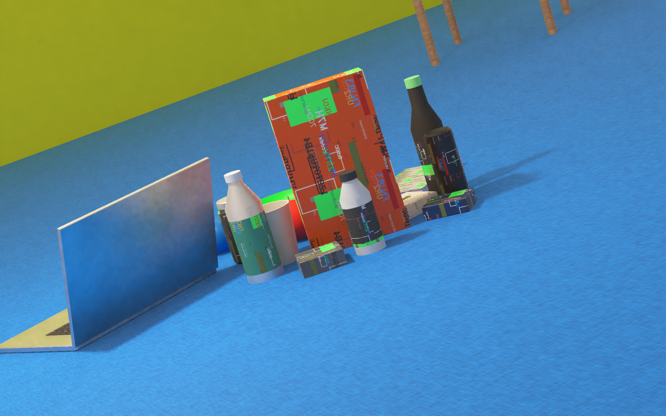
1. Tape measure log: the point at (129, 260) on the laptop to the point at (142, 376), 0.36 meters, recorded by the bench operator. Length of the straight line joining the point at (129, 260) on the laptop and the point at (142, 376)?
0.36 meters
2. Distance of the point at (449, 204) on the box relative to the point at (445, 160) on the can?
0.11 meters
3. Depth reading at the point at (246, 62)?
5.96 meters
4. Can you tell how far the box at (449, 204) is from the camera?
2.5 meters
